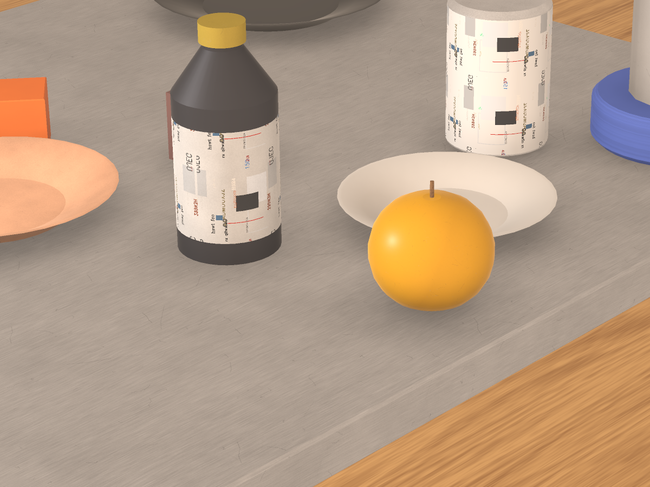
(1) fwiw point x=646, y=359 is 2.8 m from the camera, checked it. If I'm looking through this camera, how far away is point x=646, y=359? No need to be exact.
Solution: 2.8 m
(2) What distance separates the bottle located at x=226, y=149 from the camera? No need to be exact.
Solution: 1.2 m
